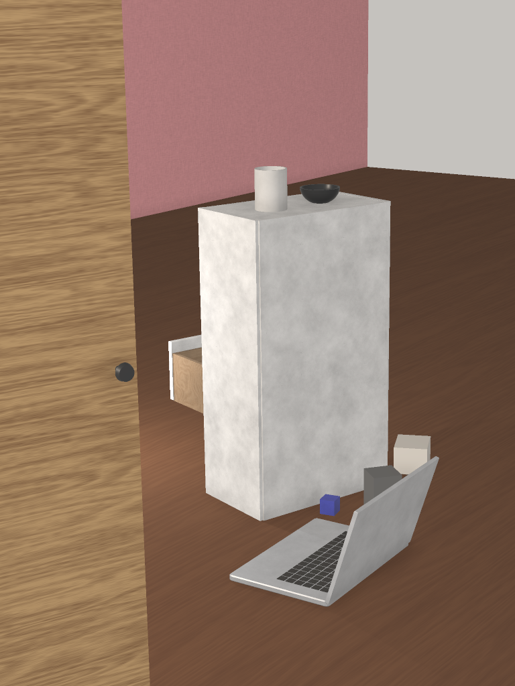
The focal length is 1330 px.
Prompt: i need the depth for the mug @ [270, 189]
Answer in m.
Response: Around 2.75 metres.

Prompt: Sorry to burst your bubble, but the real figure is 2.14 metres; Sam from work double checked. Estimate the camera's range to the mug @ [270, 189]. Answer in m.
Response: 2.14 metres.

